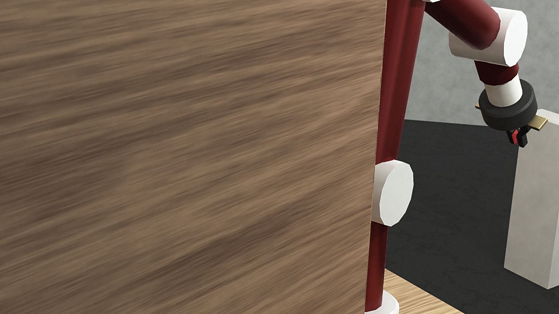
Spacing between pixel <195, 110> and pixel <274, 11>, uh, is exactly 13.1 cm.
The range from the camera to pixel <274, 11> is 89.6 cm.
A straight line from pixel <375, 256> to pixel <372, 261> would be 0.9 cm long.
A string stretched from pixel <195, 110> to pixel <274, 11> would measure 13.1 cm.
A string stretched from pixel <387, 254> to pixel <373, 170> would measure 243.4 cm.
